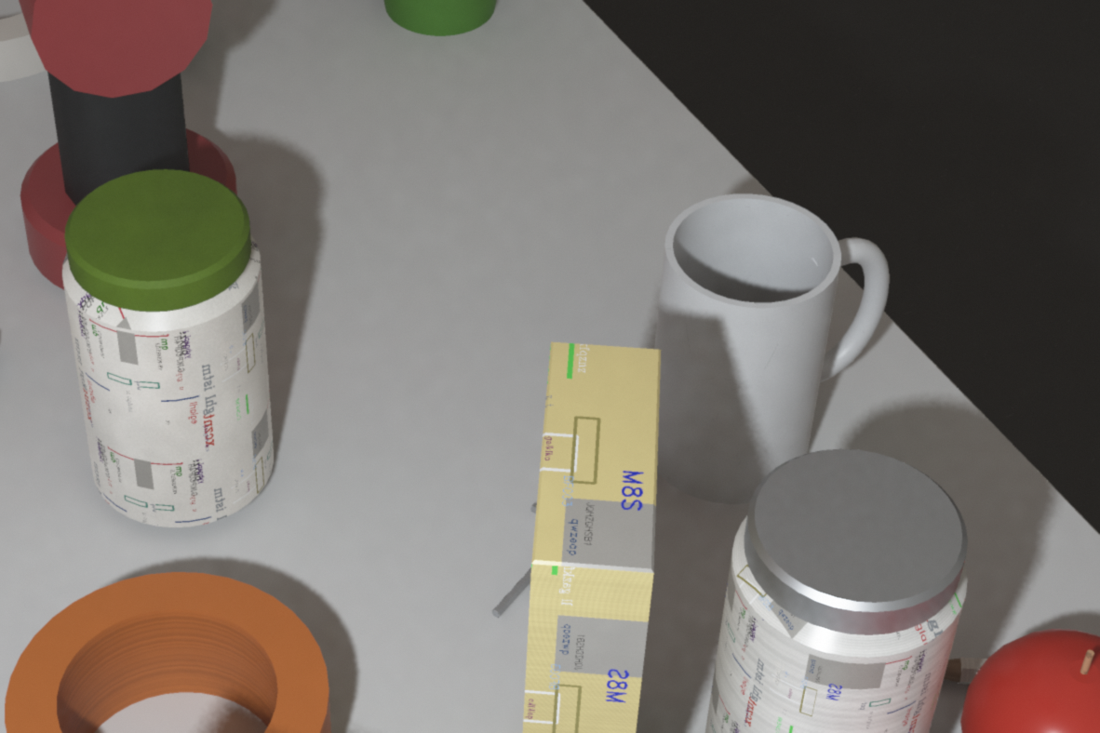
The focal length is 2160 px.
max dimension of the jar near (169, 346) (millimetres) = 142
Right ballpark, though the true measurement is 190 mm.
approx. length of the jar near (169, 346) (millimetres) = 190
